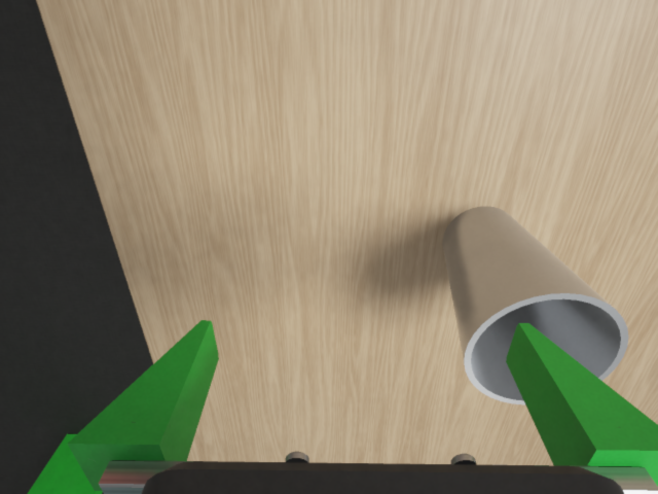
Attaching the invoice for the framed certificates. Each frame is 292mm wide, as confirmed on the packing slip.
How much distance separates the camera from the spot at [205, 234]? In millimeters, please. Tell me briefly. The camera depth at the spot at [205, 234] is 274mm.
